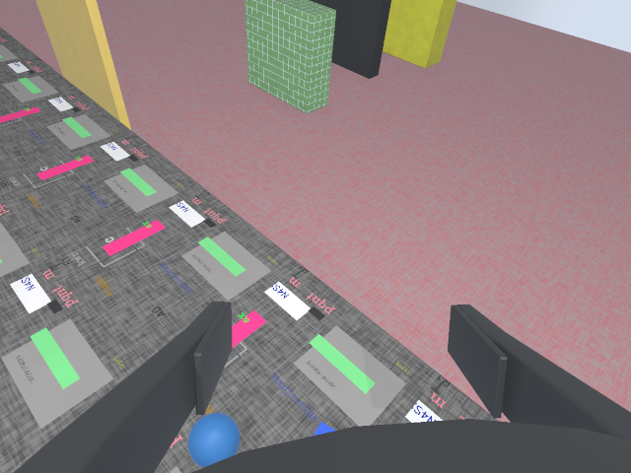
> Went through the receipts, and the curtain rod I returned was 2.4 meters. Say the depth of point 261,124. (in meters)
2.151 meters
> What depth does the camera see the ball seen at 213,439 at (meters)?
0.329 meters
